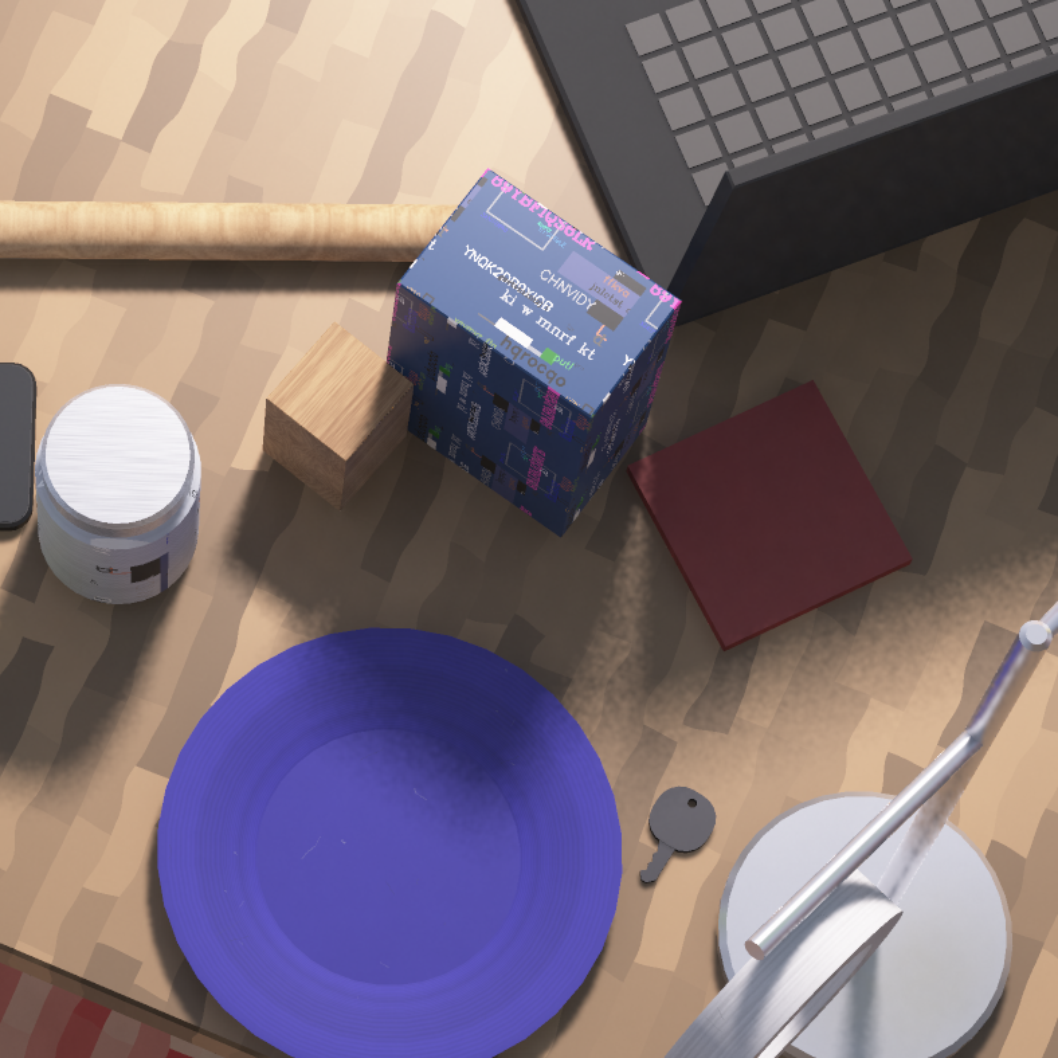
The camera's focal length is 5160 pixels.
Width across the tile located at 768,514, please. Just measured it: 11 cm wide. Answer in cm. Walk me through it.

True size = 11.0 cm (given)
So the width is 11.0 cm.
